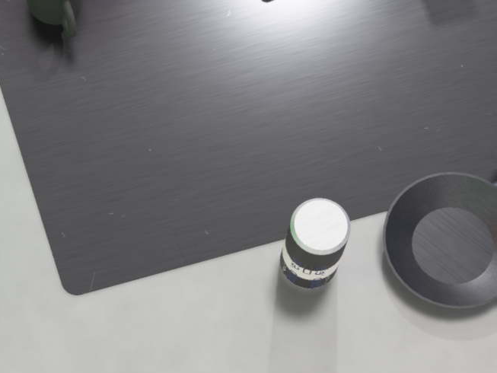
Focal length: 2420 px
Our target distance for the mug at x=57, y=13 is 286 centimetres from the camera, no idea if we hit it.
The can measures 6 centimetres across.
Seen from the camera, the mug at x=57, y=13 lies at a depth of 283 centimetres.
